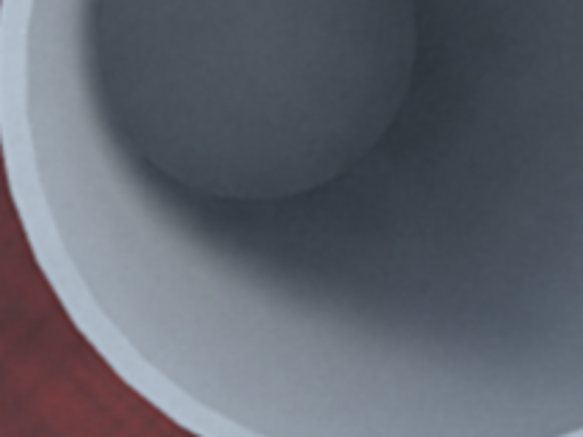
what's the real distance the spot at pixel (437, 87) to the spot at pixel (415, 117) Approx. 0.007 meters.
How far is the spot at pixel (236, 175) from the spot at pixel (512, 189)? Approx. 0.062 meters.
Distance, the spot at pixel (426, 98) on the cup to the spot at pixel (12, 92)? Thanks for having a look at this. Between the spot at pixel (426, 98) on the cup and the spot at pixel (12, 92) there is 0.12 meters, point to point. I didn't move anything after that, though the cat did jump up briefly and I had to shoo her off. 0.12 meters.
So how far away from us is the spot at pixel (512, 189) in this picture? Approx. 0.212 meters.
